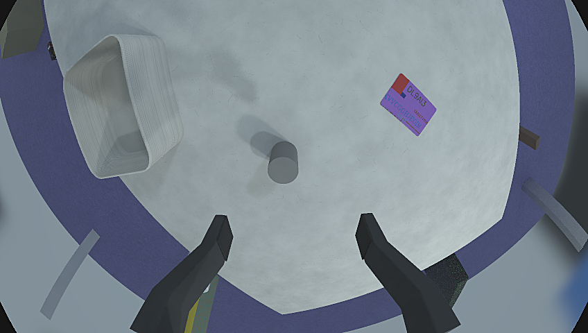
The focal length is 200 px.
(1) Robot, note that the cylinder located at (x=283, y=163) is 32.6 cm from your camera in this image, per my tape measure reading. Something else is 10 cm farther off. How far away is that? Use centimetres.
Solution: Going by the figure you gave, it's 42.6 cm.
